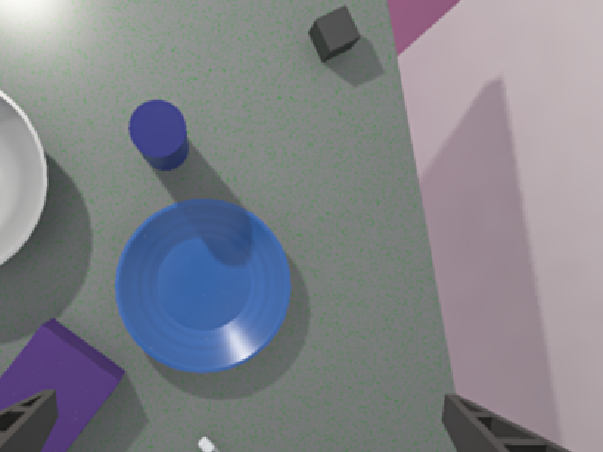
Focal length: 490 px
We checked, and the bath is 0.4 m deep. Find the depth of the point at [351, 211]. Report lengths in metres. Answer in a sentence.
That's 0.448 meters.

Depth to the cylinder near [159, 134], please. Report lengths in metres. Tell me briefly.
Somewhere near 0.338 meters.

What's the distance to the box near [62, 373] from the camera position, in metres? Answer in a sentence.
The camera is 0.363 meters from the box near [62, 373].

